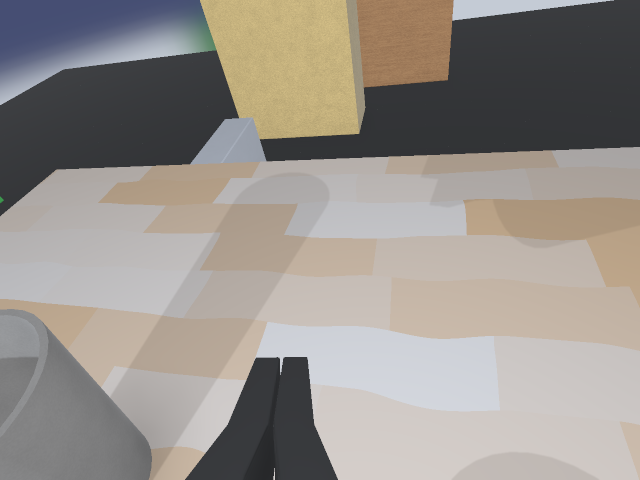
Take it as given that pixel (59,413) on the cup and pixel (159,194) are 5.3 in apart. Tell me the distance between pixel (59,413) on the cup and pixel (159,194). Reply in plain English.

It comes to 5.3 in.

